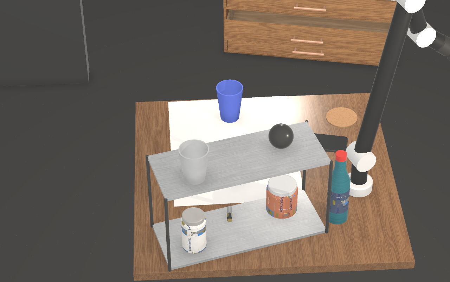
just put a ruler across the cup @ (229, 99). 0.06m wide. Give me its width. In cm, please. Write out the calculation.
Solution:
True span ≈ 6.0 cm (given)
There's nothing to calculate: the width is 6.0 cm.
